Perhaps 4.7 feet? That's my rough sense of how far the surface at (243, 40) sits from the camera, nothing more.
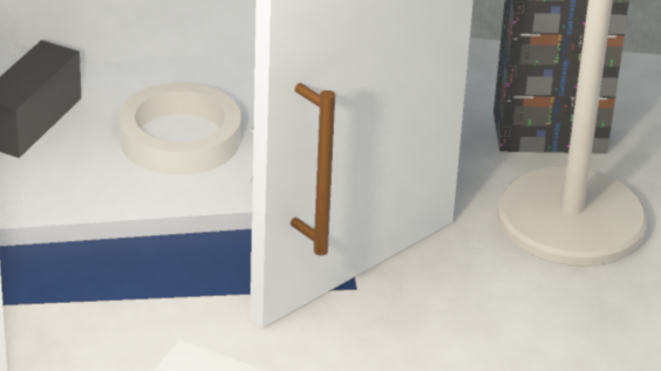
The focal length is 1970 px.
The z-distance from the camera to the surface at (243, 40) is 5.8 feet.
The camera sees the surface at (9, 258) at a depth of 5.1 feet.
